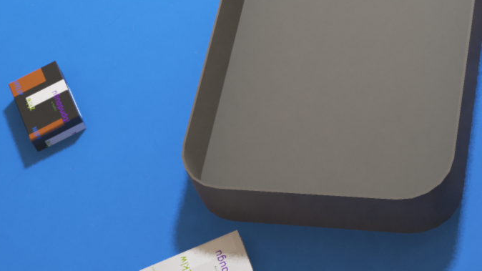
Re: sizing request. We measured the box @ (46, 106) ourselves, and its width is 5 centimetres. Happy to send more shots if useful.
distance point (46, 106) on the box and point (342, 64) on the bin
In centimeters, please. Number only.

27

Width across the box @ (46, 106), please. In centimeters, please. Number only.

5

